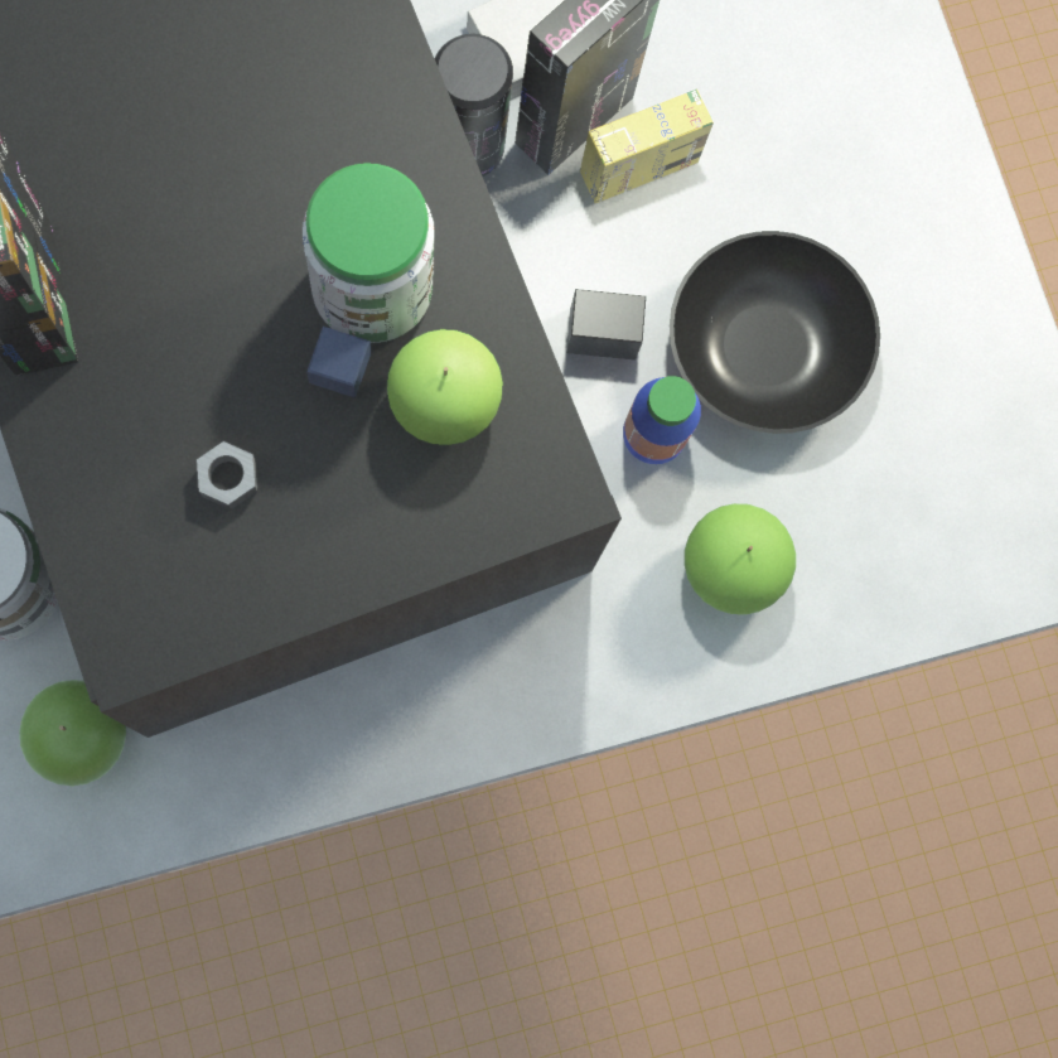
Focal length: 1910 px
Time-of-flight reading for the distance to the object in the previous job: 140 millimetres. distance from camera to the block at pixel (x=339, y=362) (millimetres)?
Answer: 1101 millimetres
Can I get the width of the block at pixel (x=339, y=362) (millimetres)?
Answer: 31 millimetres
